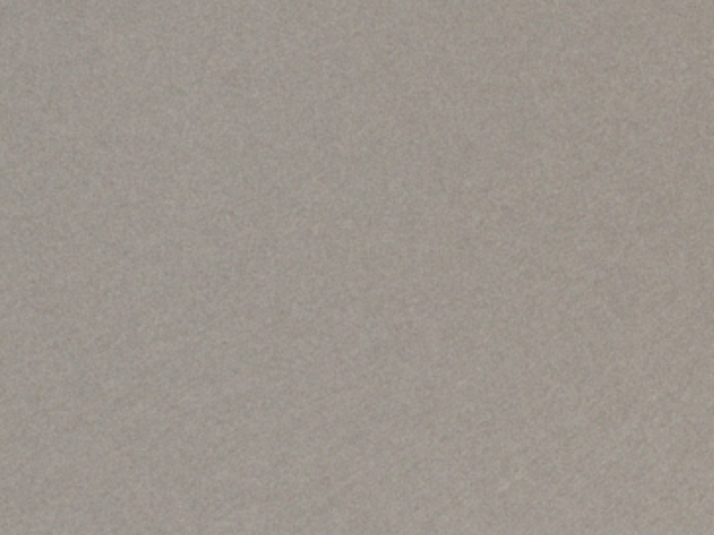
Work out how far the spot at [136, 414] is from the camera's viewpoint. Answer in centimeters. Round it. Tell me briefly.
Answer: Maybe 86 cm.
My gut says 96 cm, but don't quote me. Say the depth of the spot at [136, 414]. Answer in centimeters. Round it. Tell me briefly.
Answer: About 86 cm from the camera.
